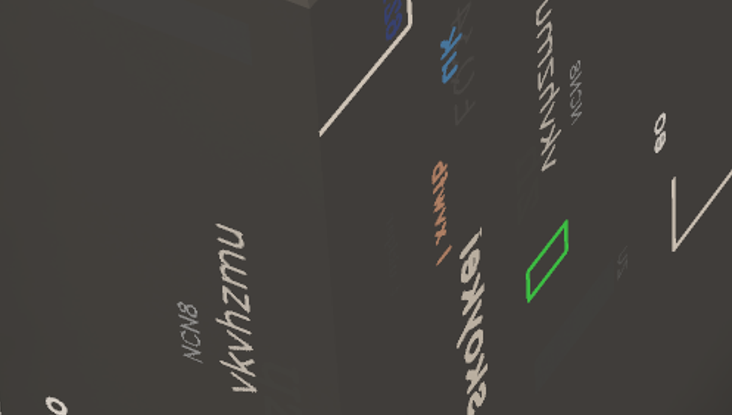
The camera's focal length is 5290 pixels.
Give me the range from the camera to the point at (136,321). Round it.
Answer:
80 cm.
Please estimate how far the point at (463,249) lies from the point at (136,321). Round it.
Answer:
5 cm.
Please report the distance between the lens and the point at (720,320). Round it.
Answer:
92 cm.
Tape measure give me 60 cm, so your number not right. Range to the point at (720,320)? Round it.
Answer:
60 cm.
